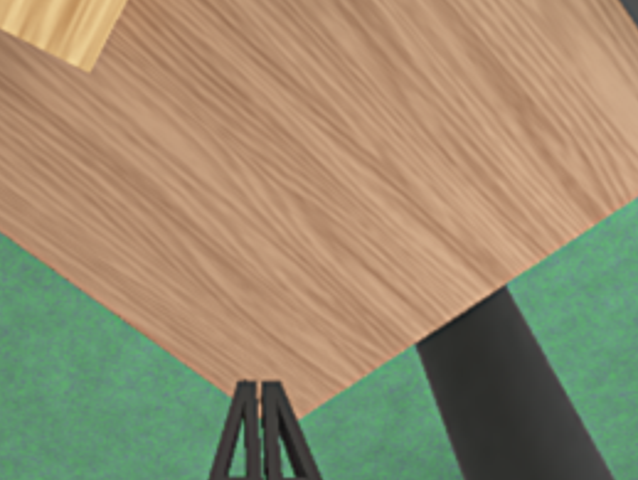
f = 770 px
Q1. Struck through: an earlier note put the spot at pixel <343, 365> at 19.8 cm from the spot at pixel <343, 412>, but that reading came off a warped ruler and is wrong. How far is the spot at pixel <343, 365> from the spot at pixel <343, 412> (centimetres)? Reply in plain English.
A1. Measured point to point, the spot at pixel <343, 365> and the spot at pixel <343, 412> are 115.5 cm apart.

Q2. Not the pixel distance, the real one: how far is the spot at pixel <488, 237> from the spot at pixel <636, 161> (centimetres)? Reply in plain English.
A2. The spot at pixel <488, 237> and the spot at pixel <636, 161> are 6.1 cm apart.

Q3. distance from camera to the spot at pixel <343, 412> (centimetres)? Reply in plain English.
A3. The depth of the spot at pixel <343, 412> is 148.8 cm.

